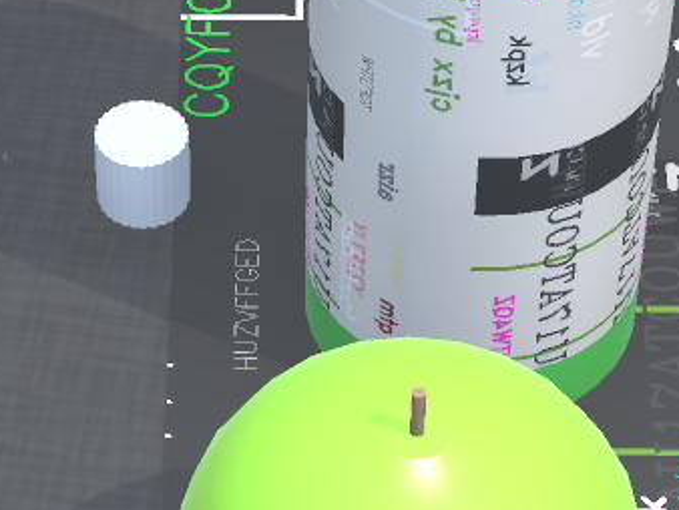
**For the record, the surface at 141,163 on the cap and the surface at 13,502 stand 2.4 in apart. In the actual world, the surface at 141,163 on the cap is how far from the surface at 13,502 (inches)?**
2.4

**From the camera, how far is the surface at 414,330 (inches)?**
19.7

